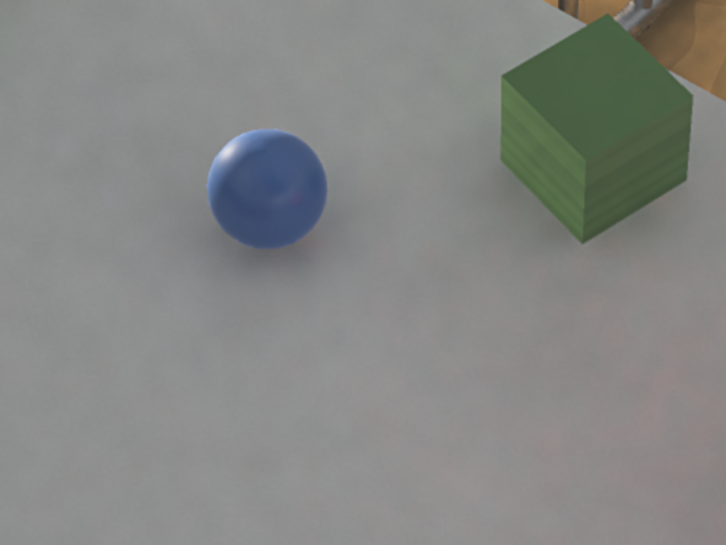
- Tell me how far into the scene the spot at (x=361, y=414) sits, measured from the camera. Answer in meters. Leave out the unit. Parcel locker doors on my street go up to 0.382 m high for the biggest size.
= 0.703
